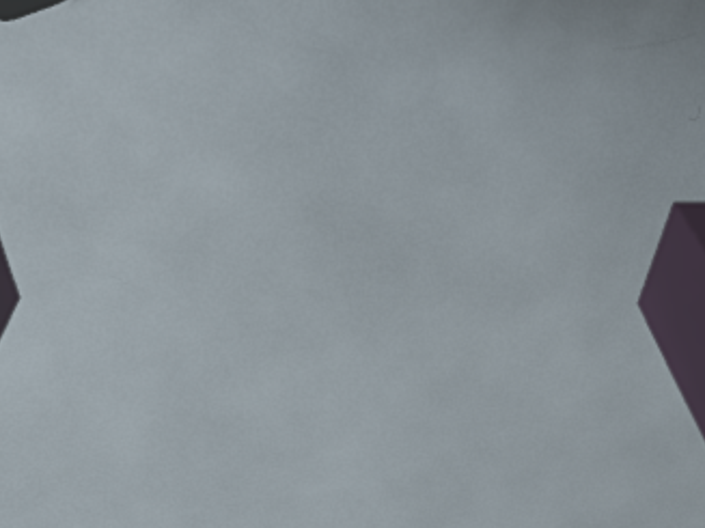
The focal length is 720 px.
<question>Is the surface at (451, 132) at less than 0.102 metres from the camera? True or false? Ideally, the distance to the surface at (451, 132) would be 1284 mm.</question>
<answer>False</answer>
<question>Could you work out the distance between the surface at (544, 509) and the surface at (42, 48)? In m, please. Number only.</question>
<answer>0.177</answer>
